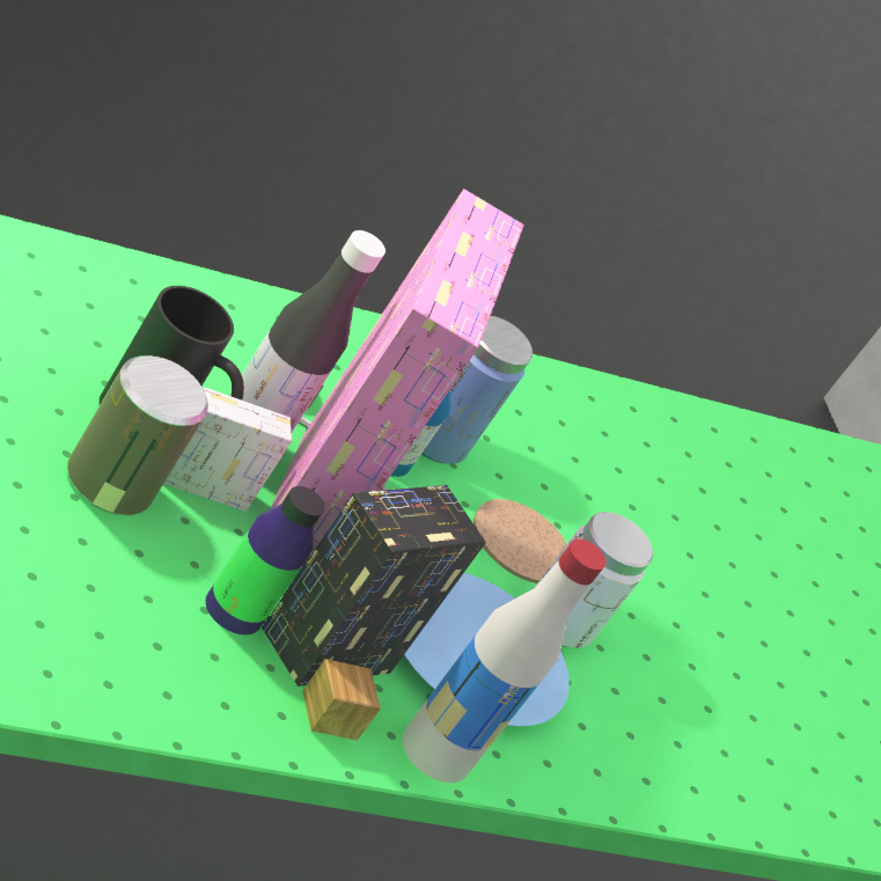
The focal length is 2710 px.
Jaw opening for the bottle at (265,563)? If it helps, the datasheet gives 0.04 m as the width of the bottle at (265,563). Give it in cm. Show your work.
Physical size: about 4.0 cm (given)
So the width is 4.0 cm.
